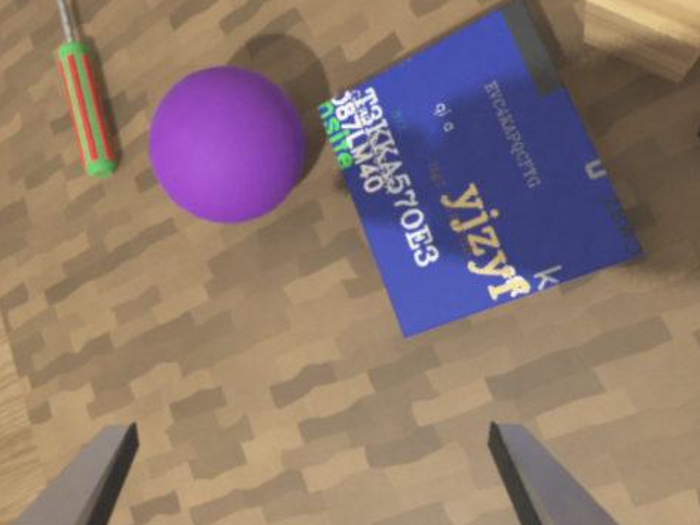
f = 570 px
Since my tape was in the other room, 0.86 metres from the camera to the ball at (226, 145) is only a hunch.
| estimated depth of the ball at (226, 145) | 0.21 metres. |
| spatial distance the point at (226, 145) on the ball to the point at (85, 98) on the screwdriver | 0.14 metres. |
